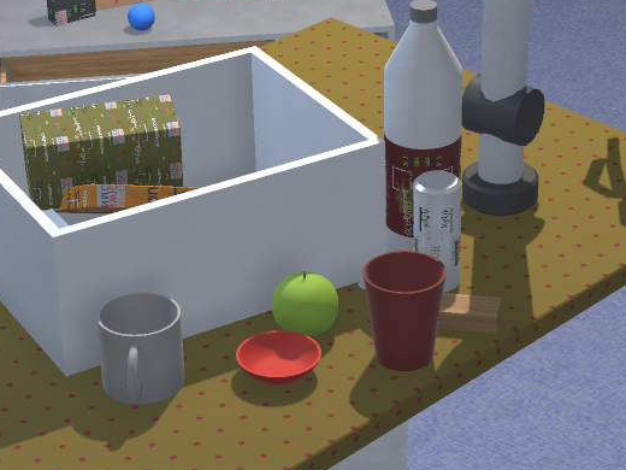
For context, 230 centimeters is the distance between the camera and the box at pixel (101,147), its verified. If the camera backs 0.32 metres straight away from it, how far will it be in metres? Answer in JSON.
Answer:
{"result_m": 2.62}
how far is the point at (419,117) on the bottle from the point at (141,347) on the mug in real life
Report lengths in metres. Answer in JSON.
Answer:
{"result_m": 0.42}
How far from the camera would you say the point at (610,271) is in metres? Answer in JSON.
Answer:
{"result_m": 2.39}
